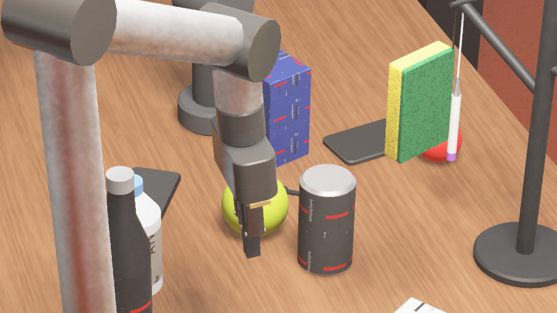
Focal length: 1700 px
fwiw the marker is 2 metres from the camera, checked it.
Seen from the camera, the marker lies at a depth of 2 metres.
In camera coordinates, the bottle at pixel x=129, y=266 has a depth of 1.8 metres.
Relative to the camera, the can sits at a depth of 1.9 metres.
